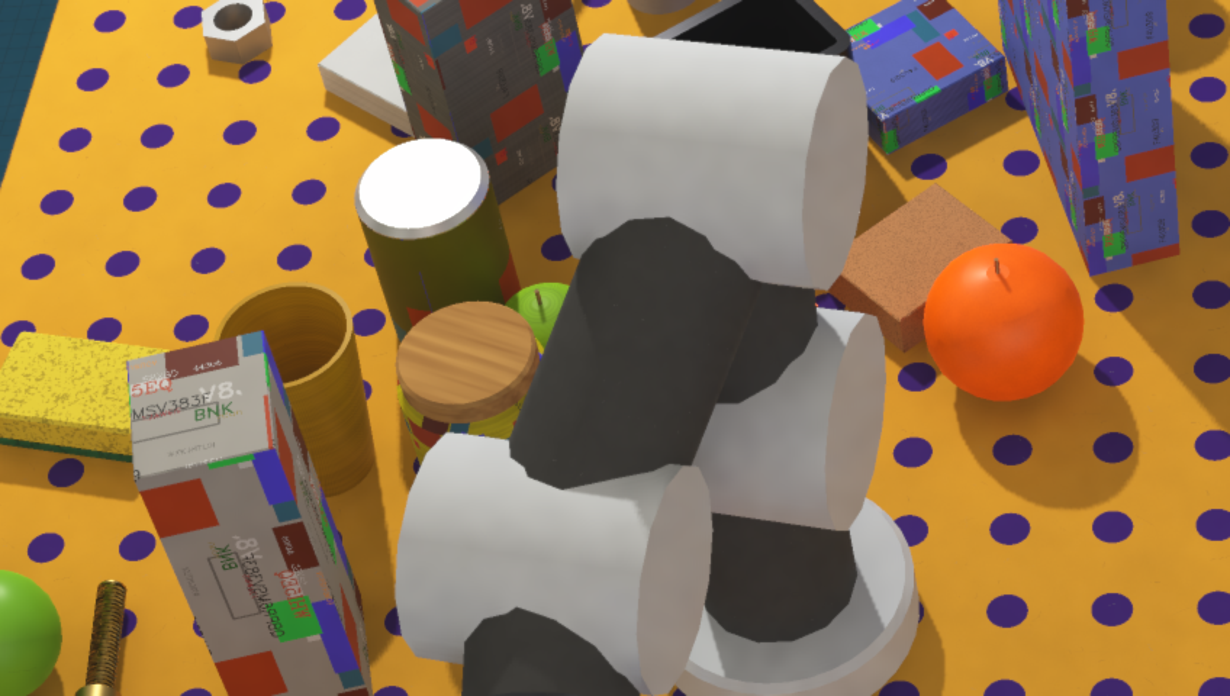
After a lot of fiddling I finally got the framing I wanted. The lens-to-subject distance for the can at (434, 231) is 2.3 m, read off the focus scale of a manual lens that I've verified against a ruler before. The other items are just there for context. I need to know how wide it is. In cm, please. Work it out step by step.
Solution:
Depth = 230.0 cm (your figure)
Opposite edges: (370, 253), (498, 211)
Apparent size = √((498 - 370)² + (253 - 211)²) = 135 px
Focal length ≈ 3280 px
True size = depth × apparent size / focal length = 230.0 × 135 / 3280 = 9.5 cm
